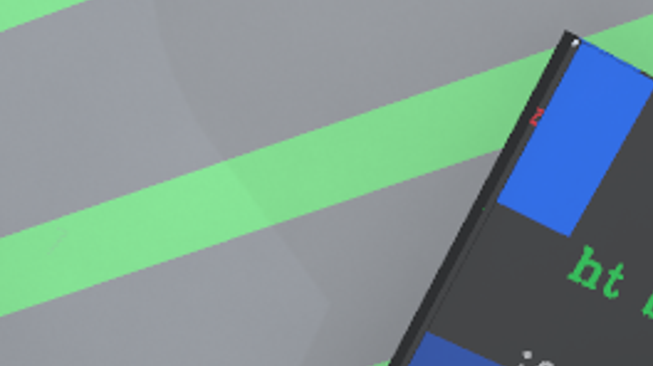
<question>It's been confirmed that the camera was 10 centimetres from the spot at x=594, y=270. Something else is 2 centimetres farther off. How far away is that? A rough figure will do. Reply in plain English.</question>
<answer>That would be 12 centimetres.</answer>
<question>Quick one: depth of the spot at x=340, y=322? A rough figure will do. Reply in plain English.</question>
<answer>12 centimetres.</answer>
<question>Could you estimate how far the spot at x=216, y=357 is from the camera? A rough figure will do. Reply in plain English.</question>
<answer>The camera is 12 centimetres from the spot at x=216, y=357.</answer>
